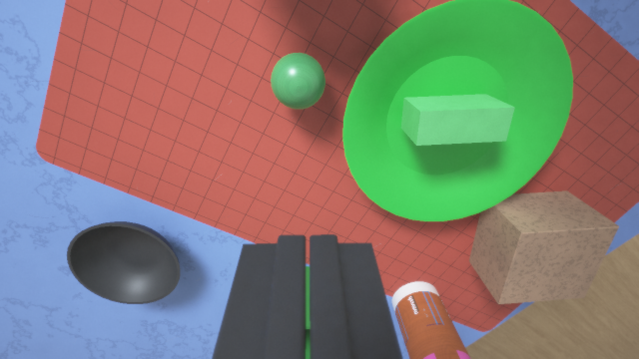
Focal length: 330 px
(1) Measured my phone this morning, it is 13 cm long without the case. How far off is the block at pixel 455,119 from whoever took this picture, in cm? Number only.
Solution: 25.2
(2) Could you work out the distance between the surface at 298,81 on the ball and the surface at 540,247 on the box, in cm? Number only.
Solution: 26.1
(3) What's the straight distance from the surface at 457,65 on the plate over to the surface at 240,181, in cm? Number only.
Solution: 22.3
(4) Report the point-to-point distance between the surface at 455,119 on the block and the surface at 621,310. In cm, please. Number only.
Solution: 192.7
